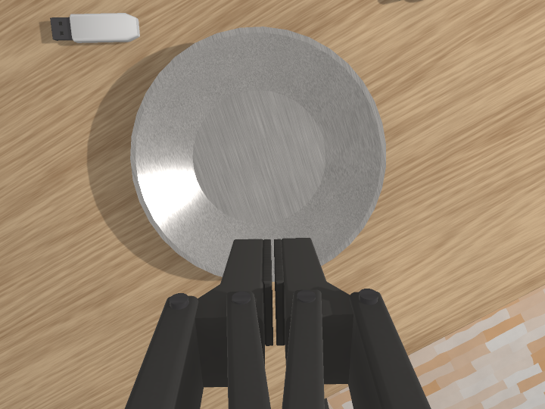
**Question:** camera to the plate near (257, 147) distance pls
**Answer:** 267mm

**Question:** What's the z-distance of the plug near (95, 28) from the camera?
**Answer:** 245mm

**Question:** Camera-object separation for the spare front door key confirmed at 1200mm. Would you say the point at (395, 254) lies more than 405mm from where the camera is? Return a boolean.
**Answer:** false

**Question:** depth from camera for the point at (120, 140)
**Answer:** 268mm

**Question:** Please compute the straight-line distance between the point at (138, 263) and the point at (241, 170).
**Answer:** 95mm

